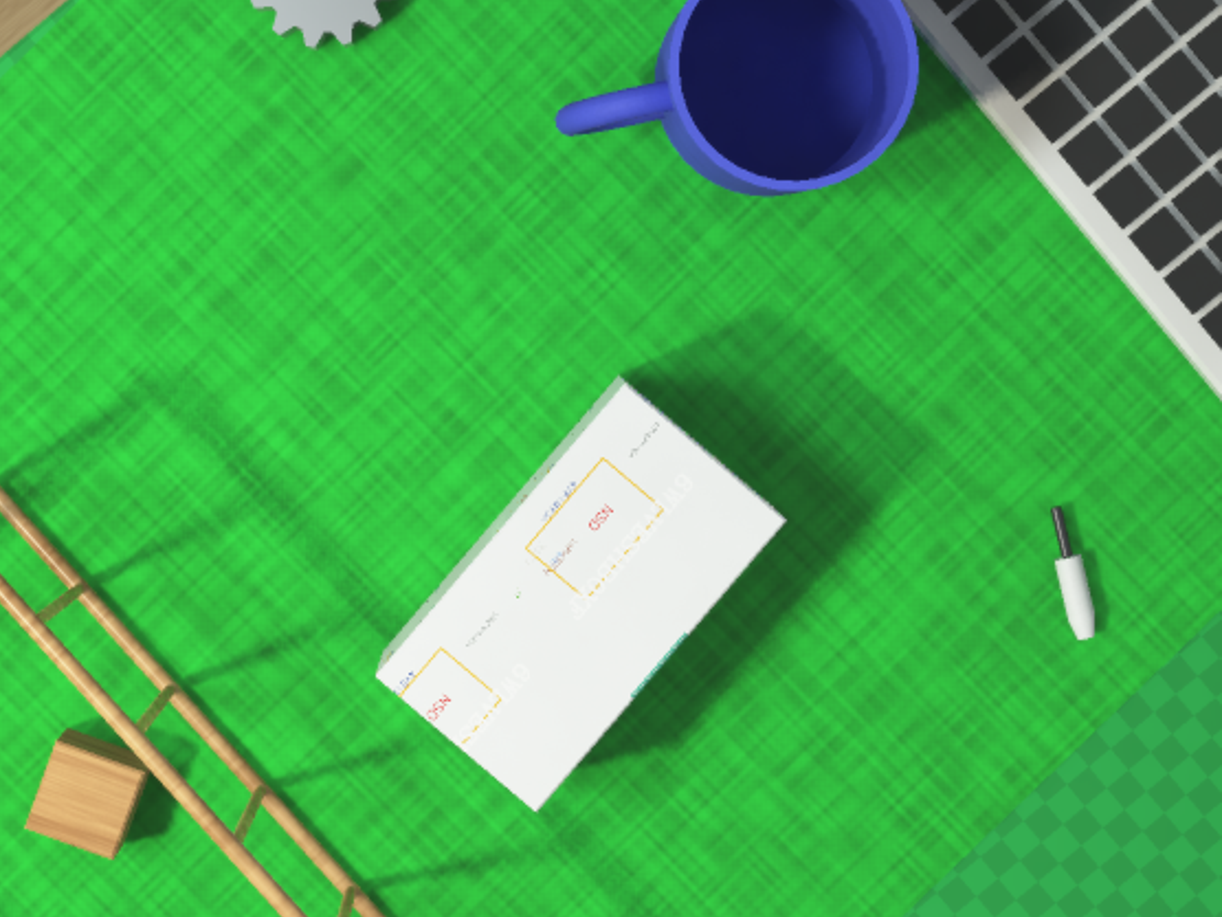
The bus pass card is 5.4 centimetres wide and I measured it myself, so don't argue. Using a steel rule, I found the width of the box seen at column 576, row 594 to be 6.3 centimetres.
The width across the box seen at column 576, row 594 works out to 6.3 centimetres.
